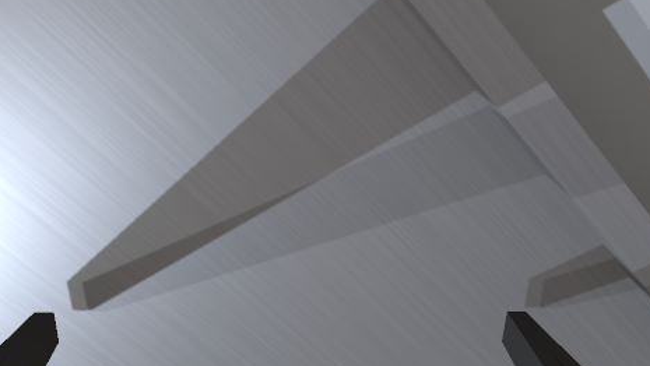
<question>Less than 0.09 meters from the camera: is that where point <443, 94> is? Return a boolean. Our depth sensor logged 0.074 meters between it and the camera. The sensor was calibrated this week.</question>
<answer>true</answer>
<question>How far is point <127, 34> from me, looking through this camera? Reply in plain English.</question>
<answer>It's 0.067 meters away.</answer>
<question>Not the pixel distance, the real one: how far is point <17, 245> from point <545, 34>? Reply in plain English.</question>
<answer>It comes to 0.079 meters.</answer>
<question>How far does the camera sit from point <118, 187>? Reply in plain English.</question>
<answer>The depth is 0.076 meters.</answer>
